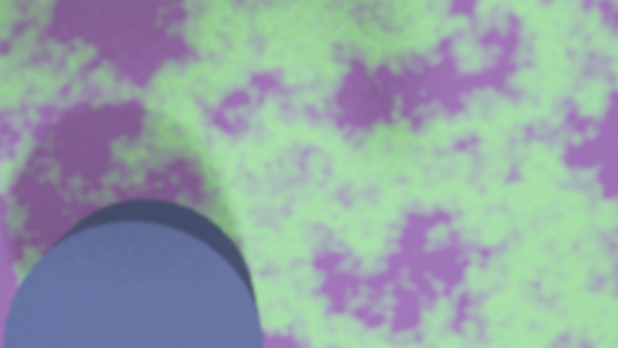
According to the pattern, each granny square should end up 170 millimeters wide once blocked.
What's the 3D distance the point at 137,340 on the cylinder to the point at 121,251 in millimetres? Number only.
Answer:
14
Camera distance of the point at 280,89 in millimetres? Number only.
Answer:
196
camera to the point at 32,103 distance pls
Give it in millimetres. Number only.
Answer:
193
